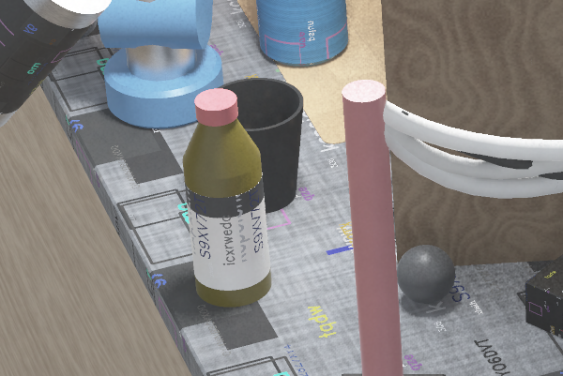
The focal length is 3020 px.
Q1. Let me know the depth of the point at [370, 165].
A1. 1.92 meters

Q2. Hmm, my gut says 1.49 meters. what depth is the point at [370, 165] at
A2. 1.92 meters

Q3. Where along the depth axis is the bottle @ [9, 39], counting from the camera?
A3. 1.87 meters

